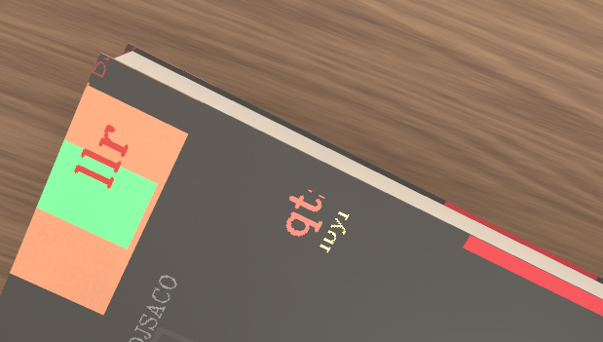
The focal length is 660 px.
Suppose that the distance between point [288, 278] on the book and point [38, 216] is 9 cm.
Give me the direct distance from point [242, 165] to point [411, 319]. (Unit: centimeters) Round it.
8
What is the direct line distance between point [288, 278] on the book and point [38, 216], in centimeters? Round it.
9
